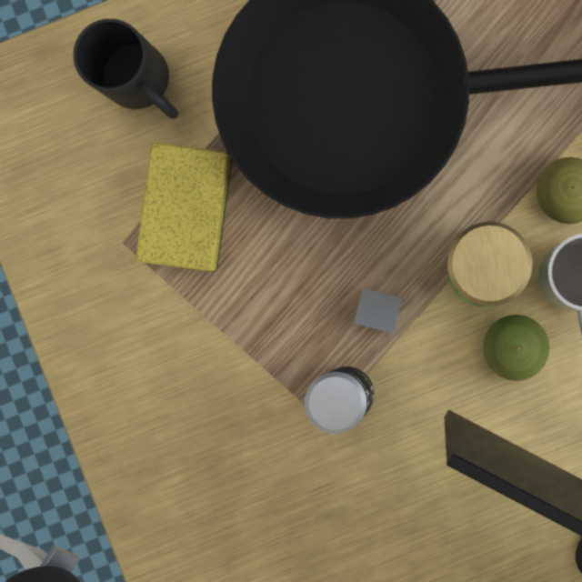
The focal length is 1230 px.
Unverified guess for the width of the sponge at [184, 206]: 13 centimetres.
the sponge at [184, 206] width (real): 7.7 centimetres.
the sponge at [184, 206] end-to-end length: 11.3 centimetres.
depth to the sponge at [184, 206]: 115.9 centimetres.
